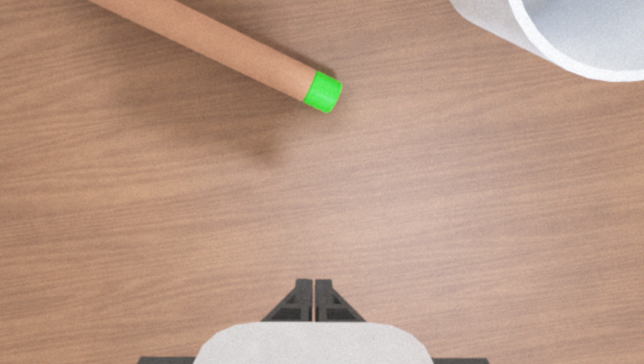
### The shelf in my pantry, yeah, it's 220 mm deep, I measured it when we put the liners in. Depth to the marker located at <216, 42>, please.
186 mm

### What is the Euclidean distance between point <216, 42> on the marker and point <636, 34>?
164 mm

